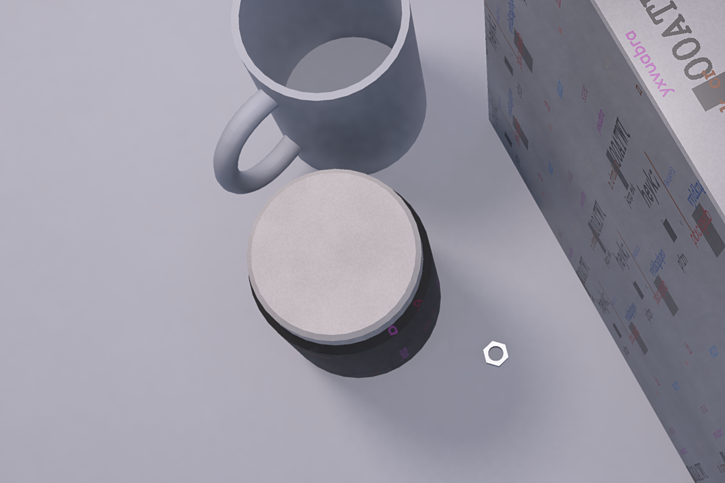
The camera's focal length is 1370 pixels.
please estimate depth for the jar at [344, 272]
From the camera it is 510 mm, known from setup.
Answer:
510 mm
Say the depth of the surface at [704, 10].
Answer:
340 mm
